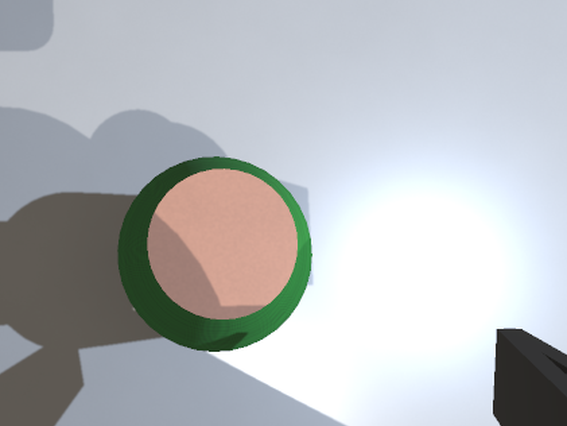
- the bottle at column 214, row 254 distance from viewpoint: 169 mm.
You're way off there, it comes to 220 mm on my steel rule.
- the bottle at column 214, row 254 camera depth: 220 mm.
